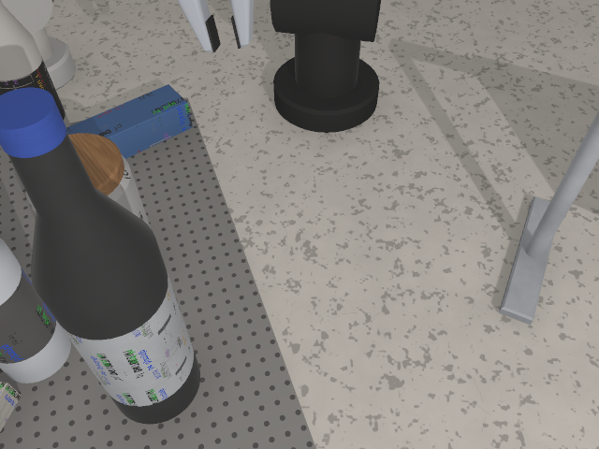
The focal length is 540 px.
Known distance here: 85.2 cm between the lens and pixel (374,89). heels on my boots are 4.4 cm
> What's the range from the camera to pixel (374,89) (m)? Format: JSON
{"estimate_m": 0.852}
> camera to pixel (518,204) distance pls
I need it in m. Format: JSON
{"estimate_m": 0.755}
